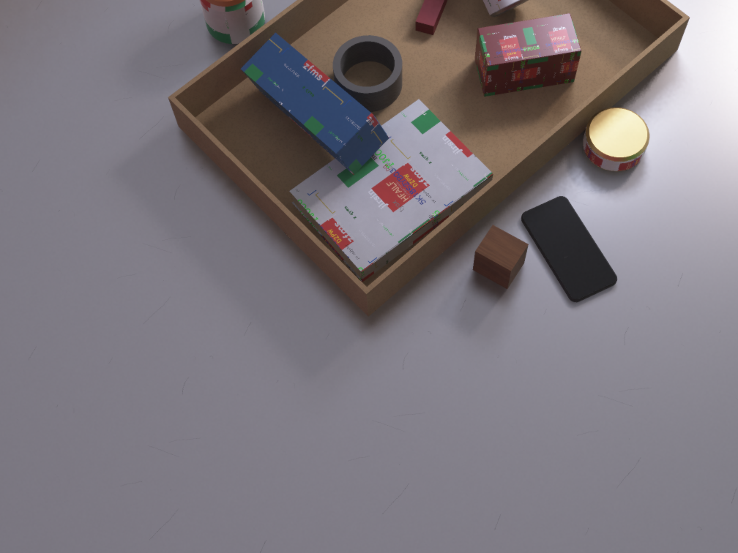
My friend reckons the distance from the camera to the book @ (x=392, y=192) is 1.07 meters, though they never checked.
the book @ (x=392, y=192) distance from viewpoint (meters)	1.46
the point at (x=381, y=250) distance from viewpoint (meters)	1.42
